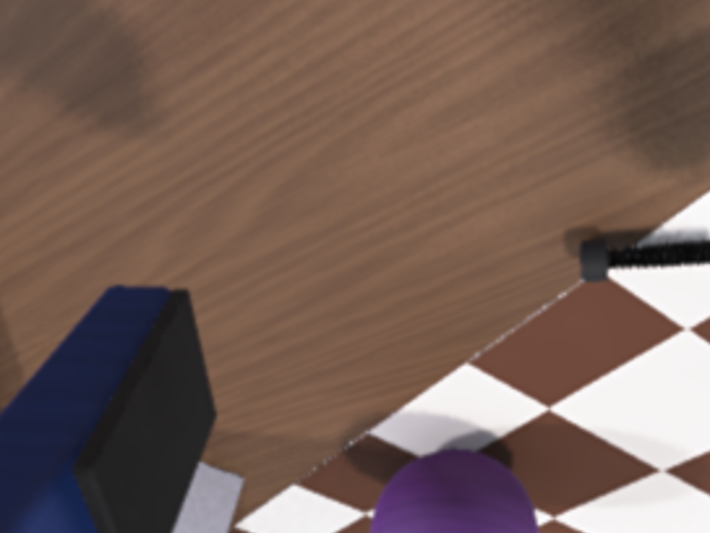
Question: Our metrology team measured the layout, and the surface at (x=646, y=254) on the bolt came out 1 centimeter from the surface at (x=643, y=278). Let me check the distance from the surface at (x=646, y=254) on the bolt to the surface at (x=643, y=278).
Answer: 1 centimeter.

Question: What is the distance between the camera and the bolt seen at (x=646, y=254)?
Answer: 10.2 centimeters.

